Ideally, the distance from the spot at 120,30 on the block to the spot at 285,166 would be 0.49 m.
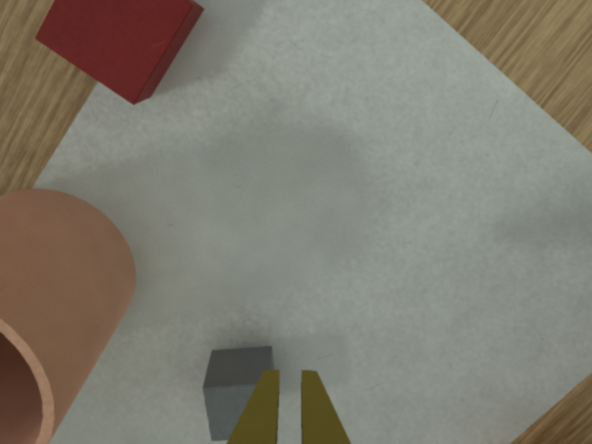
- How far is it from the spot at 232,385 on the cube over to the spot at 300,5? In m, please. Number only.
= 0.14
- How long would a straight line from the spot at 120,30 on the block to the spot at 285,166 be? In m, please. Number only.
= 0.07
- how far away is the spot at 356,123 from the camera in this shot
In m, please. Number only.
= 0.18
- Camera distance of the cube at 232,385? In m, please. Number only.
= 0.19
